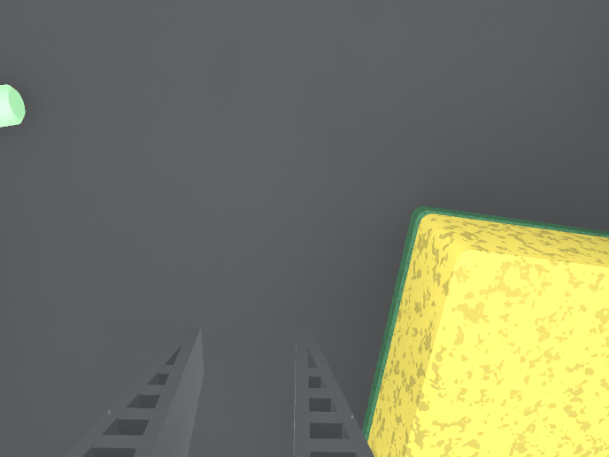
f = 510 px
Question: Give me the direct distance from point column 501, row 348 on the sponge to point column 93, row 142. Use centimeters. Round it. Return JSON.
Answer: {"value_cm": 10}

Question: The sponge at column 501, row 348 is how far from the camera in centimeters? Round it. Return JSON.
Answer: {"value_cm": 10}

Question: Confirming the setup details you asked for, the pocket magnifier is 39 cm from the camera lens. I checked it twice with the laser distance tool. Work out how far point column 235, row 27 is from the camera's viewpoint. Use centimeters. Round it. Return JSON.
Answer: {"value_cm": 11}

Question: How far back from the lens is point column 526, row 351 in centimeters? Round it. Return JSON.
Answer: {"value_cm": 10}

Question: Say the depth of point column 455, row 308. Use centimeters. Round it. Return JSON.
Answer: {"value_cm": 10}

